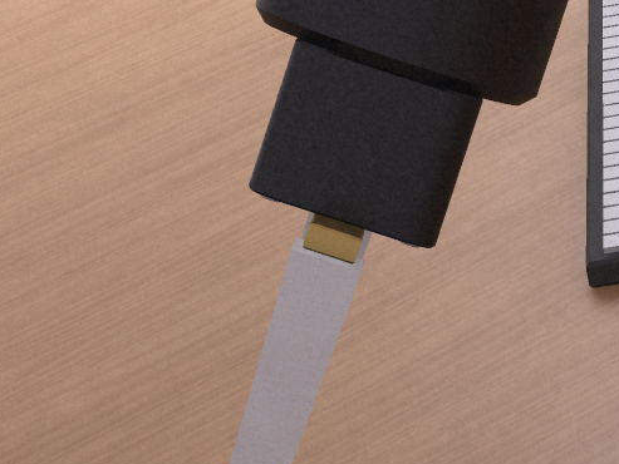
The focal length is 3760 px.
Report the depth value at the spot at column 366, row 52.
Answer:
84.2 centimetres
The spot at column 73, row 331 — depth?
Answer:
192.1 centimetres
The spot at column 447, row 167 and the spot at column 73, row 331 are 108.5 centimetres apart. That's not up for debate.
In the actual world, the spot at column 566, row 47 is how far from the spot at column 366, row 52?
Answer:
135.1 centimetres
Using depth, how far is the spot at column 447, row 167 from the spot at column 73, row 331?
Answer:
108.5 centimetres
